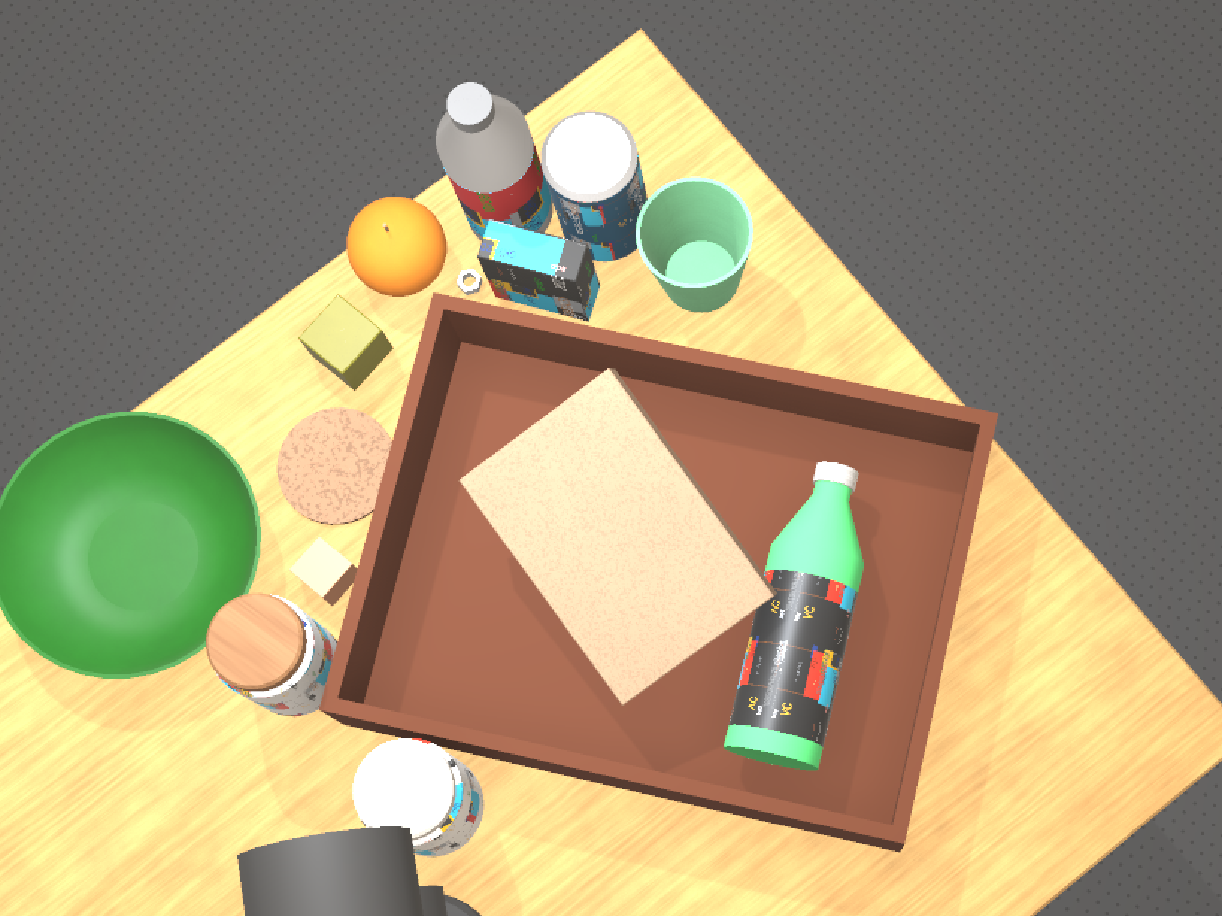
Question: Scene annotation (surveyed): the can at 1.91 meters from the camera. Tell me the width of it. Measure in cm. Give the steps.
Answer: Distance from the camera = 191.0 cm, as given
Edge pixels: (552, 200), (640, 172)
Span in the image = √((640 − 552)² + (200 − 172)²) = 92 px
Focal length ≈ 2080 px
Physical span = distance from the camera × span in the image / focal length = 191.0 × 92 / 2080 = 8.4 cm
